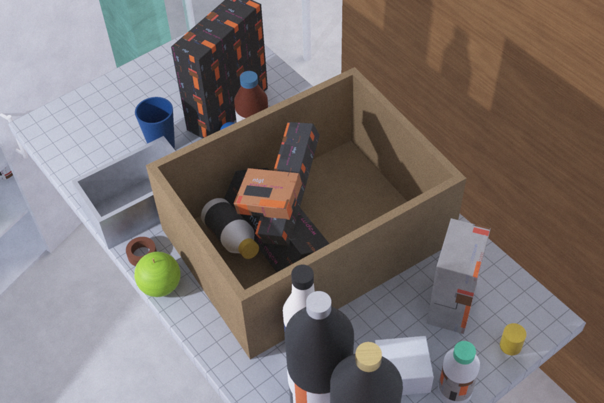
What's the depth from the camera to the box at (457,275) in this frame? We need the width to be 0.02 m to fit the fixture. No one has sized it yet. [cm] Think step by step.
Physical size ~ 6.0 cm
Edge pixels: (435, 270), (477, 281)
Size in pixels = sqrt((477 - 435)**2 + (281 - 270)**2) = 43 px
Focal length ~ 860 px
Distance = focal length * physical size / size in pixels = 860 * 6.0 / 43 = 120.0 cm
